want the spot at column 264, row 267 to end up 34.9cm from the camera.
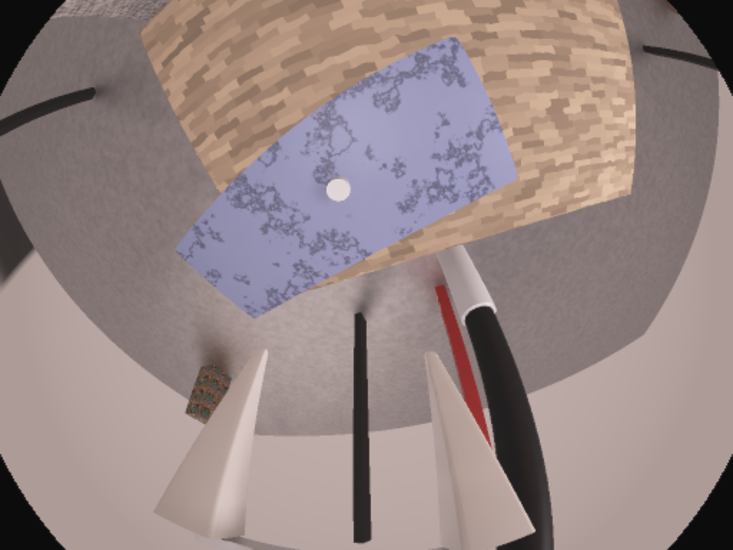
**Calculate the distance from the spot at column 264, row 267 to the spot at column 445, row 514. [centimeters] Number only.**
48.5

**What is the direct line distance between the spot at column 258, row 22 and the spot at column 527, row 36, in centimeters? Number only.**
39.3

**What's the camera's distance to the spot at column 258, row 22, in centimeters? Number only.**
20.2

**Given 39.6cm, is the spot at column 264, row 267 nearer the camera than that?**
No.

